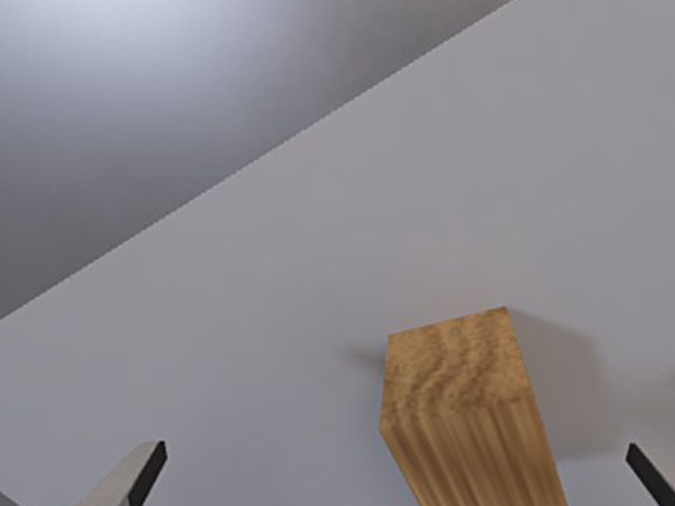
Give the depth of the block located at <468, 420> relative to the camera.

Depth: 97 millimeters.

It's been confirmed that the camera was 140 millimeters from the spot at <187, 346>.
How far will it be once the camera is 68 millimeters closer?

That would be 72 millimeters.

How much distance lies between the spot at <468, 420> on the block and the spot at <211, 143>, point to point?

87 millimeters

